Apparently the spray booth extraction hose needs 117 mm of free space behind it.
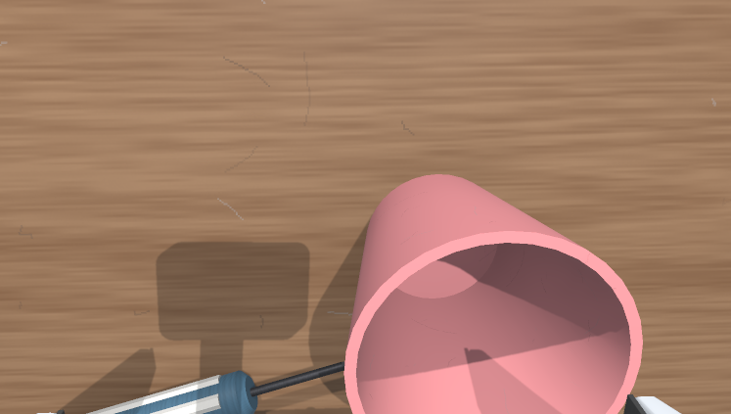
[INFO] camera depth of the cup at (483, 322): 204 mm.
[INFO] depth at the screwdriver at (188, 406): 216 mm.
